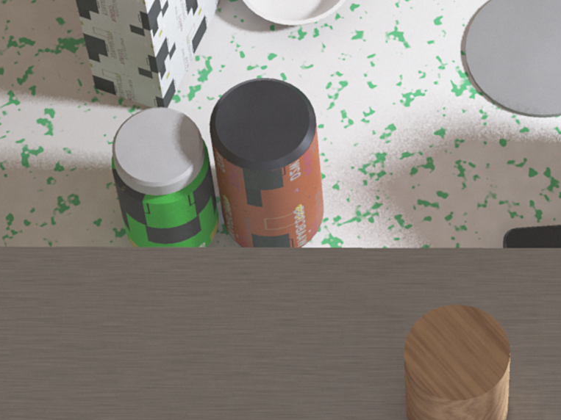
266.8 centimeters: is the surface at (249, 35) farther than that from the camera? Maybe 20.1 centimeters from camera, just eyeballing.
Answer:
no
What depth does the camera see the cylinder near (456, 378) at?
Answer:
115.7 centimeters
